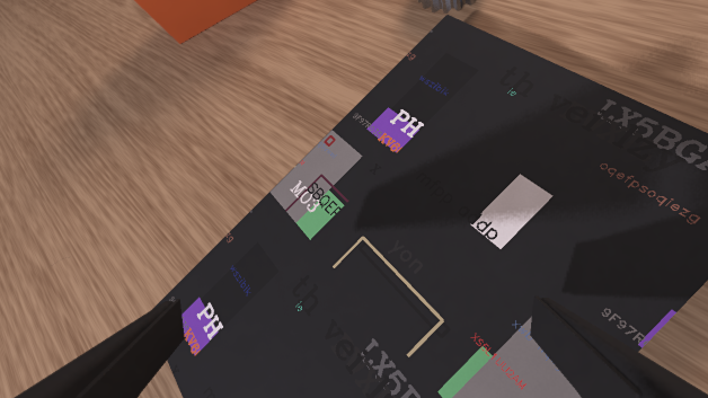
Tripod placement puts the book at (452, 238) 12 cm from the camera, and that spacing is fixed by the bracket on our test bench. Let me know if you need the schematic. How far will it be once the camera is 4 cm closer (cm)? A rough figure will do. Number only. 8
